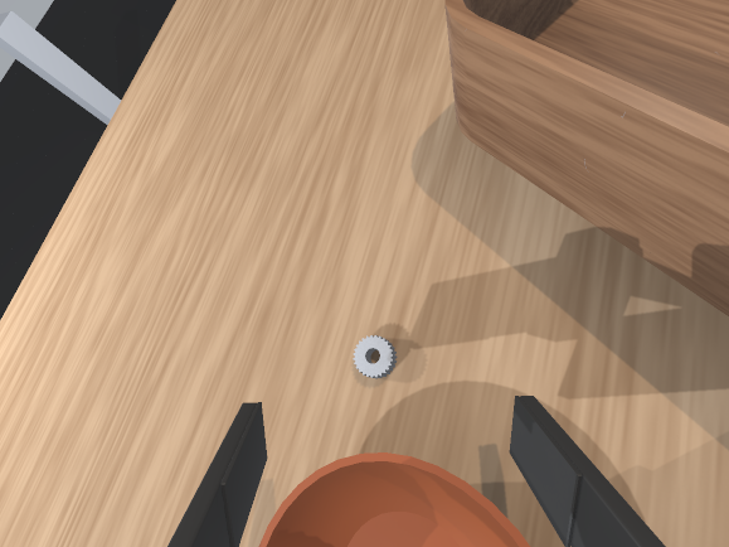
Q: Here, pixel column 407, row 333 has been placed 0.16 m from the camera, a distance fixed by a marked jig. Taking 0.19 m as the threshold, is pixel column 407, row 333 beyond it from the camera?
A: No
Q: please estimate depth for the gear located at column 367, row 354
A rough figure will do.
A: 0.16 m
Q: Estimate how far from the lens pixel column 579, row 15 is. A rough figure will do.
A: 0.18 m
